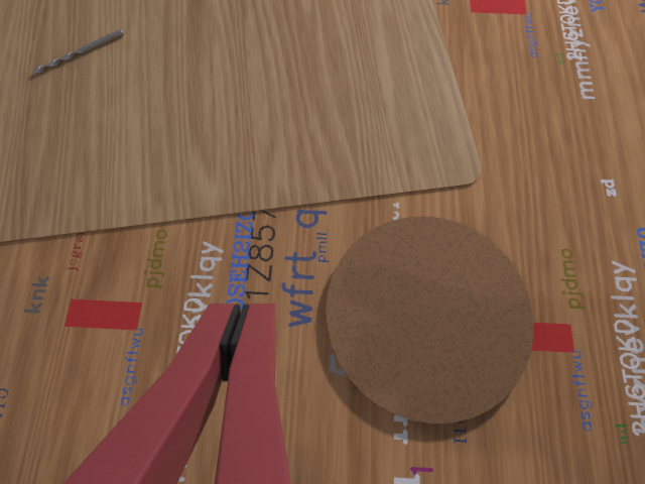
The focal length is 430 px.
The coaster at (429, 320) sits 7 inches from the camera.
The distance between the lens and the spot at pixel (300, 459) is 7 inches.
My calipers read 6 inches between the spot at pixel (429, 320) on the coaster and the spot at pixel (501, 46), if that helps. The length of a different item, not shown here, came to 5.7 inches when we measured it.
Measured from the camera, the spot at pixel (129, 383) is 7 inches away.
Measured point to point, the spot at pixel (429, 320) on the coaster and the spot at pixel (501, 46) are 6 inches apart.
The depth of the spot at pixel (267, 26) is 9 inches.
